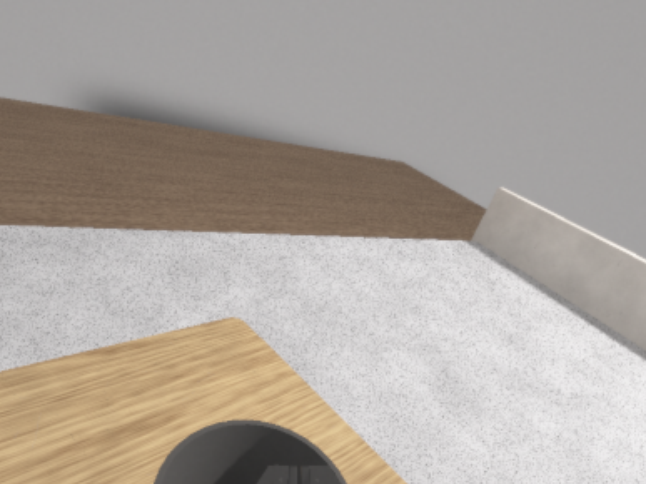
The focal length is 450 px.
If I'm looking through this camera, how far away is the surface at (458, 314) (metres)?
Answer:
0.601 m or so.
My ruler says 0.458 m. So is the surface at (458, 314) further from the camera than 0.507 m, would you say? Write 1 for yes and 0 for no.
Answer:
0
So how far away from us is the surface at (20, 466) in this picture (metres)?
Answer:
The depth is 0.182 m.
